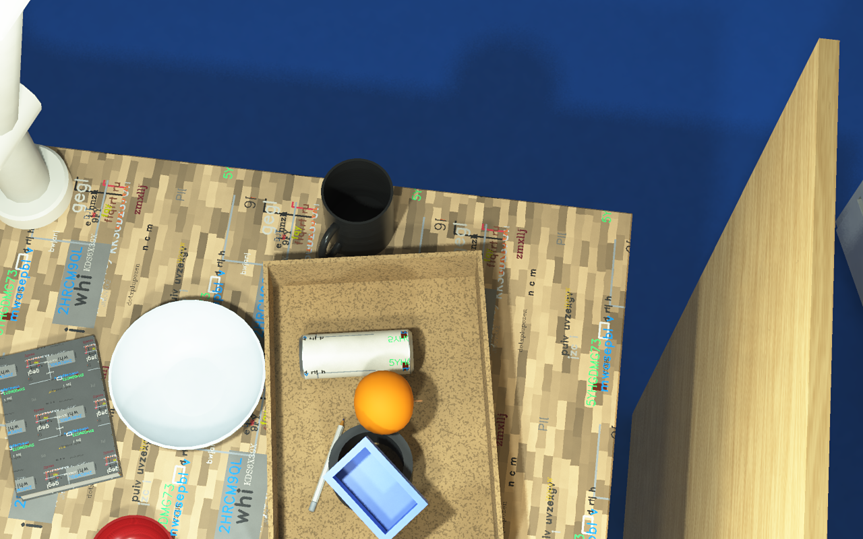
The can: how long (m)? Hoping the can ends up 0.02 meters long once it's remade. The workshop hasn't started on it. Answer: around 0.13 meters
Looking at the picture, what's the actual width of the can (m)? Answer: About 0.05 meters across.
